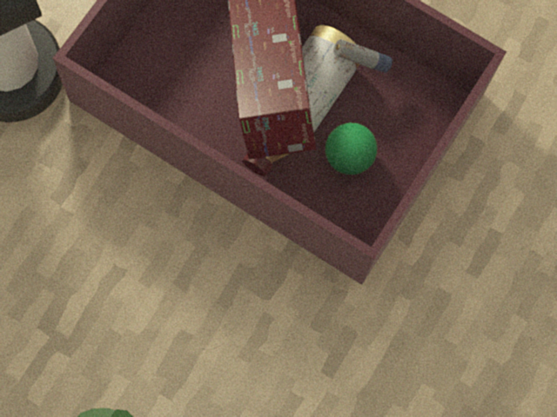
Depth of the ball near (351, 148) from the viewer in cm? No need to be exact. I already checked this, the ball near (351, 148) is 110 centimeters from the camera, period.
110 centimeters

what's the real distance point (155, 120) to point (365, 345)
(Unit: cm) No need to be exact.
28 centimeters

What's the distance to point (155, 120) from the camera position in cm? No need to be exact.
104 centimeters

